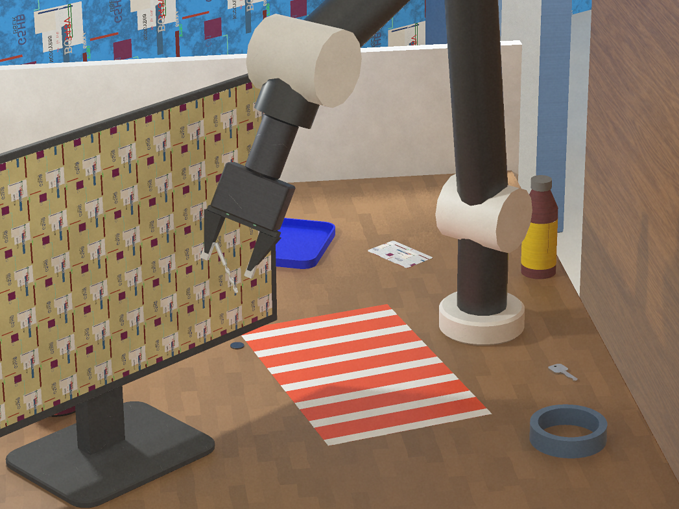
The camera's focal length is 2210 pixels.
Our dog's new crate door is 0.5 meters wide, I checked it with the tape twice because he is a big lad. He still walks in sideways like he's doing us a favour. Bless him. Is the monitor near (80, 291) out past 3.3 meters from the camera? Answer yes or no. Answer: no
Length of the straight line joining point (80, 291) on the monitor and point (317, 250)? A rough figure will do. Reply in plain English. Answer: Close to 0.7 meters.
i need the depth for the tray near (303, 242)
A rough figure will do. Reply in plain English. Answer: Its depth is about 3.3 meters.
